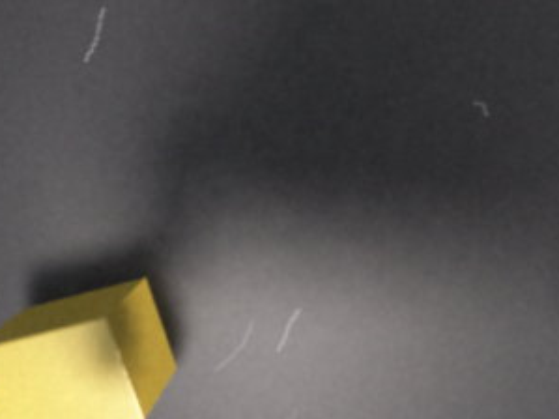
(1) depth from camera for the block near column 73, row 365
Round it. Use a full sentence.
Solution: The z-distance from the camera to the block near column 73, row 365 is 0.14 m.
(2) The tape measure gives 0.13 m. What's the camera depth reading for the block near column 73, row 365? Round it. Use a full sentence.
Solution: In camera coordinates, the block near column 73, row 365 has a depth of 0.13 m.
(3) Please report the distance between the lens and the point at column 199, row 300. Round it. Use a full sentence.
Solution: The depth at the point at column 199, row 300 is 0.15 m.
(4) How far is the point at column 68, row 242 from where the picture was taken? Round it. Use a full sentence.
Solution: The range from the camera to the point at column 68, row 242 is 0.15 m.
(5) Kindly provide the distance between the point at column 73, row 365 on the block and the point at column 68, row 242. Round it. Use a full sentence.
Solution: Between the point at column 73, row 365 on the block and the point at column 68, row 242, the distance is 0.03 m.
